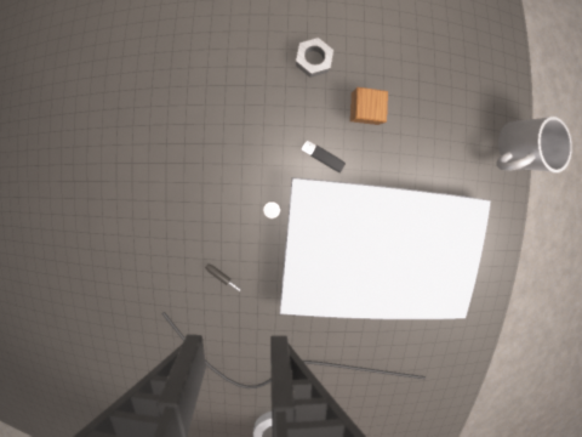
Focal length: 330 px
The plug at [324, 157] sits 14.3 inches from the camera.
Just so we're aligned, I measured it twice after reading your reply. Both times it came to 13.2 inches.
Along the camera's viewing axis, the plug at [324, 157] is 13.2 inches out.
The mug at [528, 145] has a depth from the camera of 11.3 inches.
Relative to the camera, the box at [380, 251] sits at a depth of 12.9 inches.
